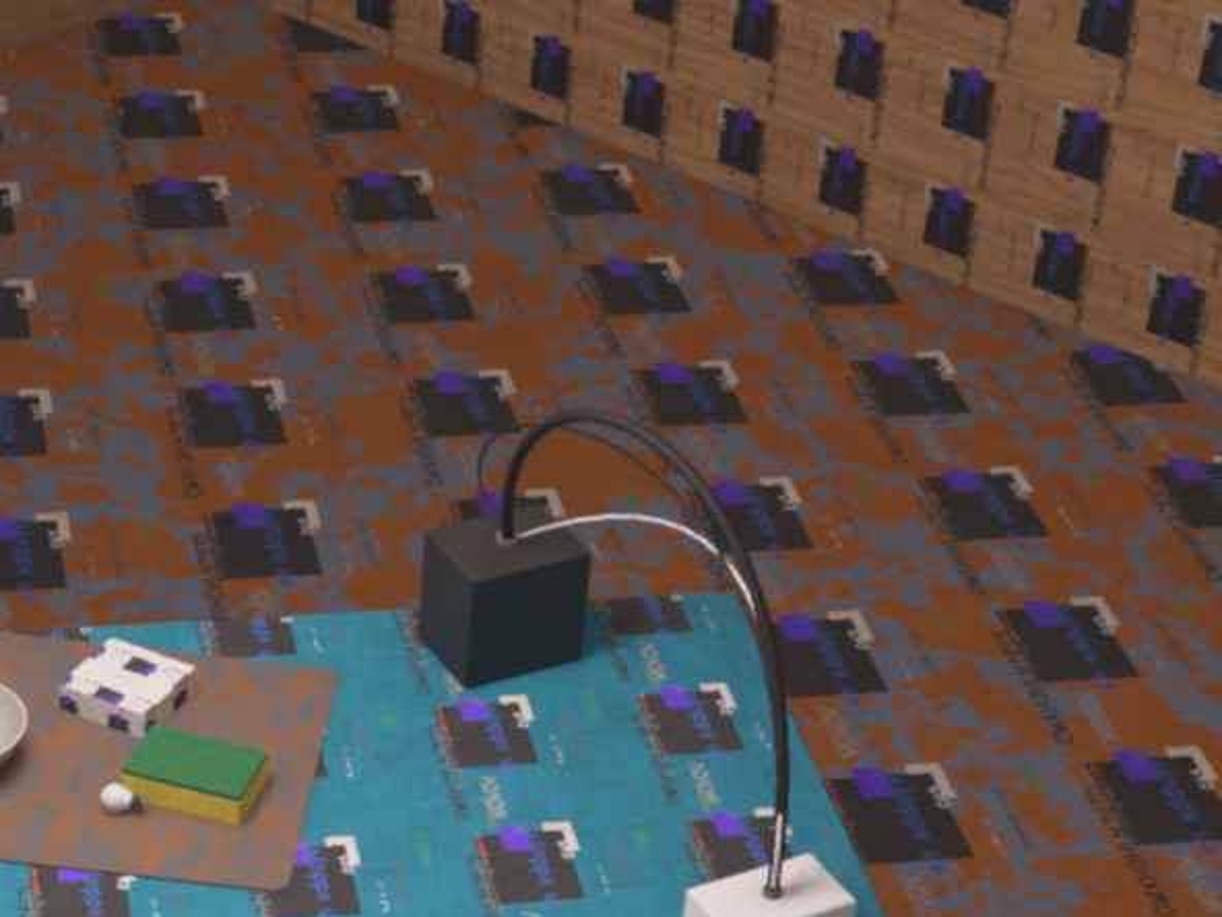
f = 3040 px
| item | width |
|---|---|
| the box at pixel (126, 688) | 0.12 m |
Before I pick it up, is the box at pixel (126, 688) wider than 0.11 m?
Yes.
